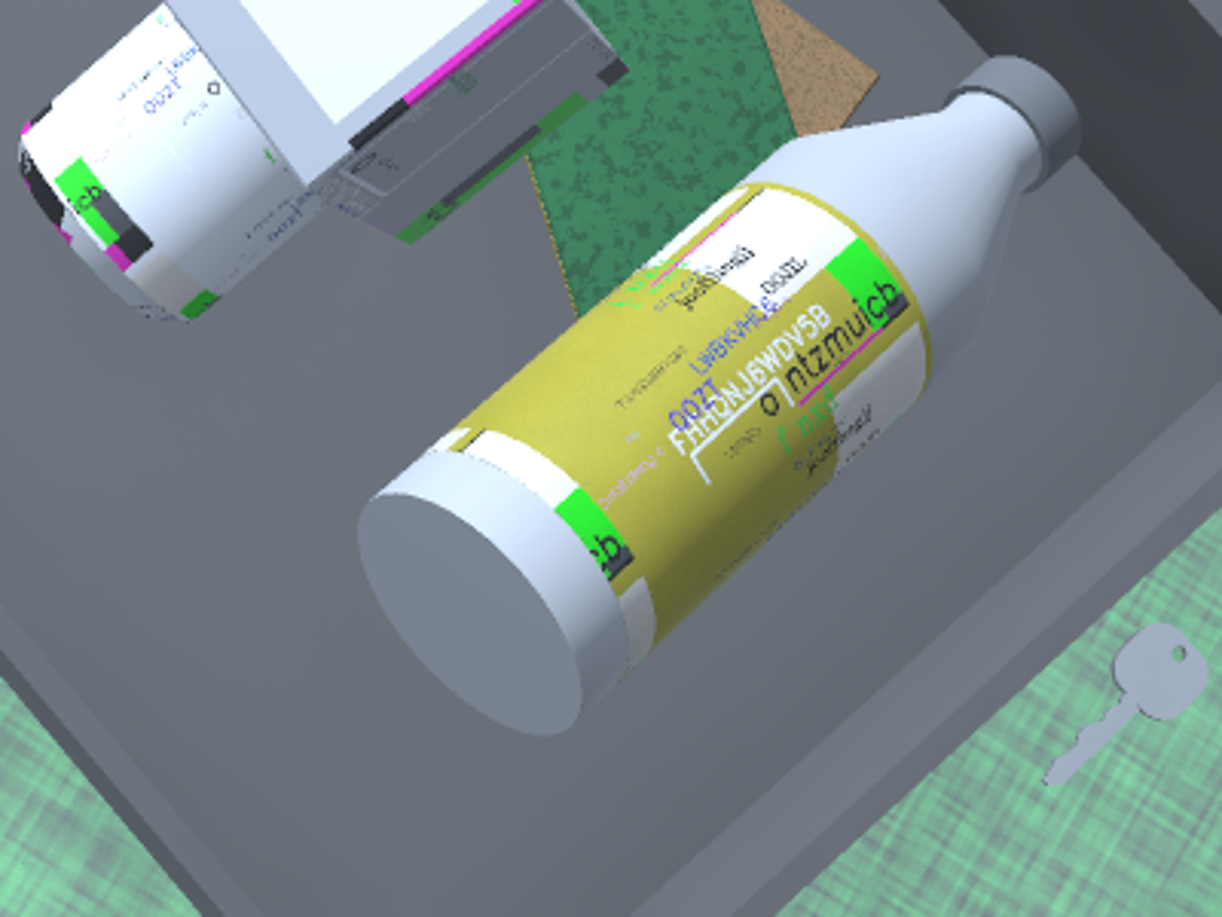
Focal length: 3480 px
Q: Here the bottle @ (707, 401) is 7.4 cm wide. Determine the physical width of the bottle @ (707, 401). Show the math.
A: Physical span = 7.4 cm (your figure)
Answer: 7.4 cm
